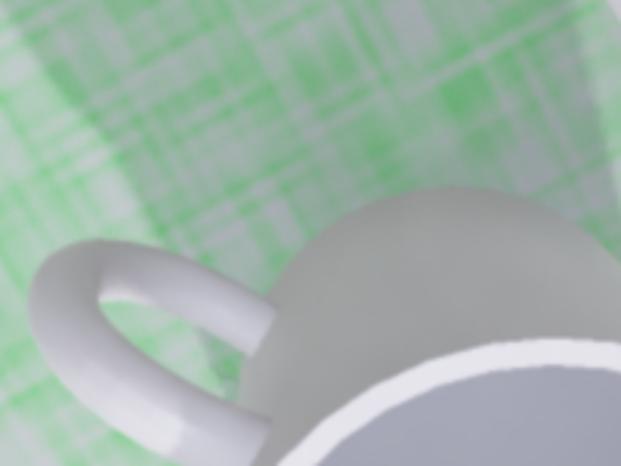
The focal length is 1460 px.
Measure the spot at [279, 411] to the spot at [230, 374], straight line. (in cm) 9.3
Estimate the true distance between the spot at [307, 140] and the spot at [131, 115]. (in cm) 3.3
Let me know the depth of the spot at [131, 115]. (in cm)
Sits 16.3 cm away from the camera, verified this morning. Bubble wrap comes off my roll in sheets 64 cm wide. 16.3
